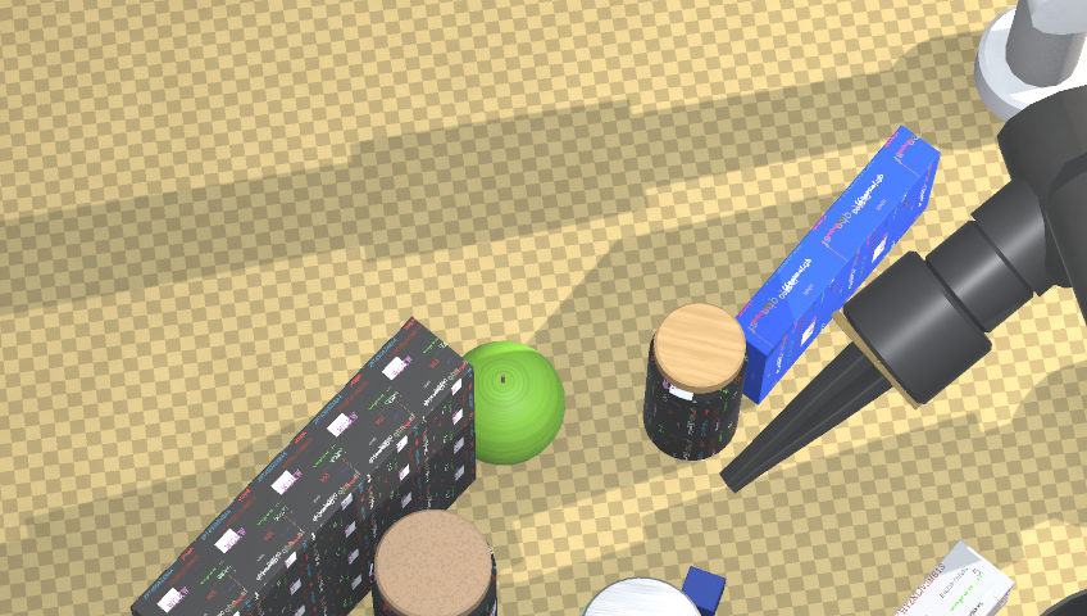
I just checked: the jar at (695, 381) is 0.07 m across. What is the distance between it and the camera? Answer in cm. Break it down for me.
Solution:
True size = 7.0 cm (from the question)
Edges: (646, 373), (742, 389)
Size in pixels = sqrt((742 - 646)^2 + (389 - 373)^2) = 97 px
Focal length ≈ 3550 px
Distance from the camera = focal length * true size / size in pixels = 3550 * 7.0 / 97 = 256.2 cm
